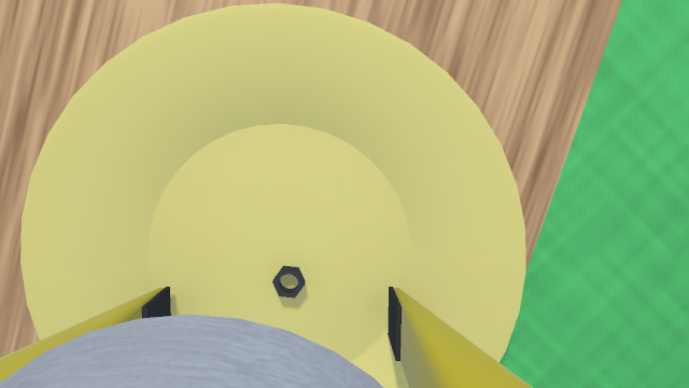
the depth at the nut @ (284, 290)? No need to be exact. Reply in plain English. Maybe 15 centimetres.
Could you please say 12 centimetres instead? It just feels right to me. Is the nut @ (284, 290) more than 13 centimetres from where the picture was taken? Yes.
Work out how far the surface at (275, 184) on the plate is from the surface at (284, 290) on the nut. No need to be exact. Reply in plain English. That's roughly 4 centimetres.
